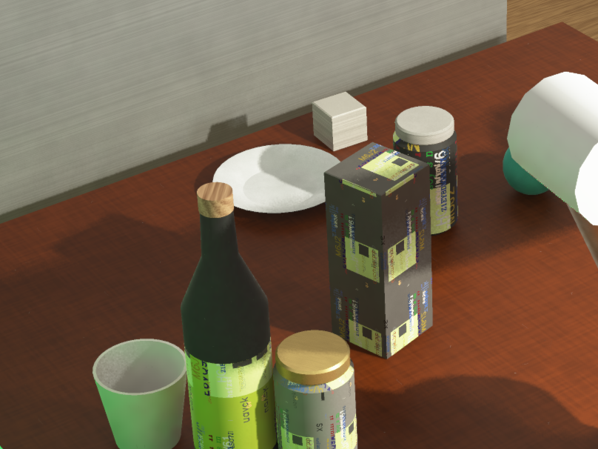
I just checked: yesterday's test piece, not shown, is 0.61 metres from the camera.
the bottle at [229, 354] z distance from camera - 1.78 metres
